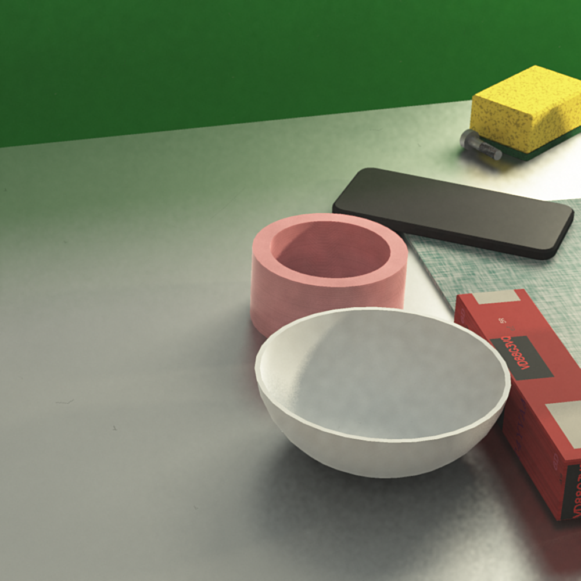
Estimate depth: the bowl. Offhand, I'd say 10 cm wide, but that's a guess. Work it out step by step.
Physical span: about 13.7 cm
Edges: (258, 384), (505, 401)
Span in the image = sqrt((505 - 258)^2 + (401 - 384)^2) = 248 px
Focal length: about 1940 px
Distance from the camera = focal length * physical span / span in the image = 1940 * 13.7 / 248 = 107.2 cm
